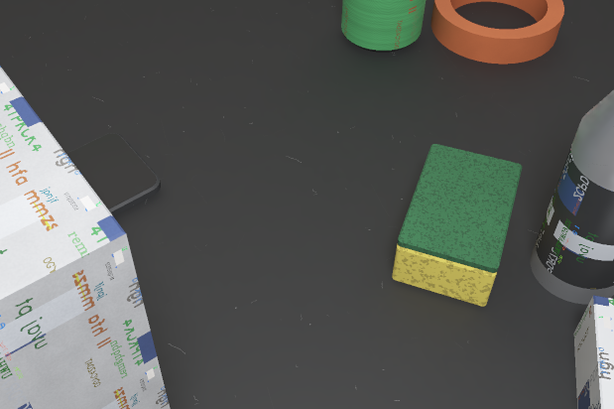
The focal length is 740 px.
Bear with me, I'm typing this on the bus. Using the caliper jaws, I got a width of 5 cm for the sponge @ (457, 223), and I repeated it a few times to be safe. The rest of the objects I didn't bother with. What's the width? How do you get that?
Physical size: about 5.0 cm (given)
So the width is 5.0 cm.
